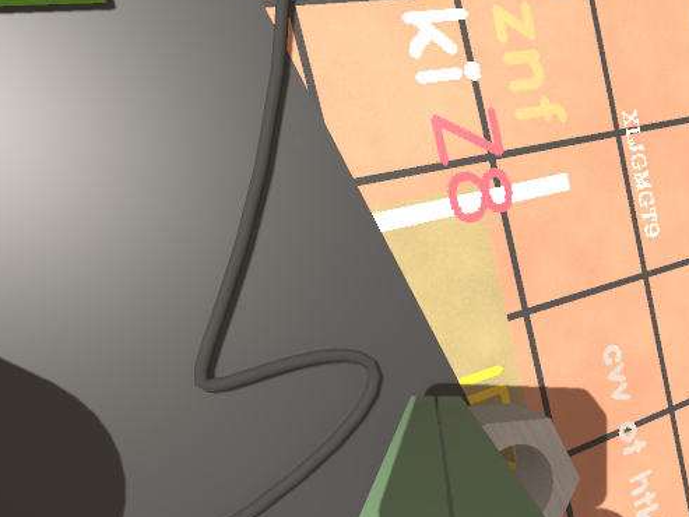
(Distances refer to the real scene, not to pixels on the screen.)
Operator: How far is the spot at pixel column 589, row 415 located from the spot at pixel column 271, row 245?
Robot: 12.5cm
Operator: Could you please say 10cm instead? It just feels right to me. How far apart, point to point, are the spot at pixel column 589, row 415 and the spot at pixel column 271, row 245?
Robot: 12.5cm
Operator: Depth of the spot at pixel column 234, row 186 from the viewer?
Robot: 13.8cm
